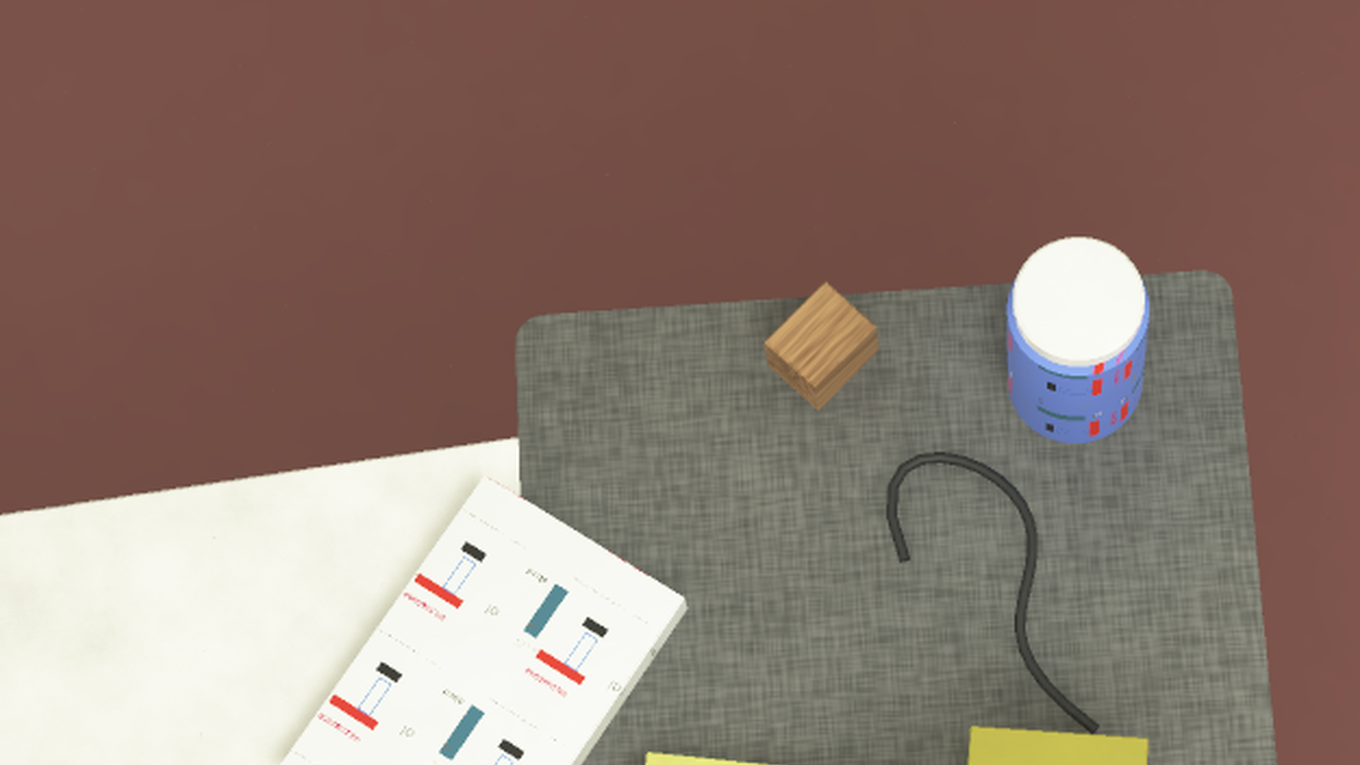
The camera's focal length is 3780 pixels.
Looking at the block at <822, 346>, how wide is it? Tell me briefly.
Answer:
Something like 6cm.
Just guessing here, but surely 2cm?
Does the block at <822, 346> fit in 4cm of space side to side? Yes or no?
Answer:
No.
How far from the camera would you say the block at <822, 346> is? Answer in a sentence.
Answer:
It's roughly 229cm from the lens.
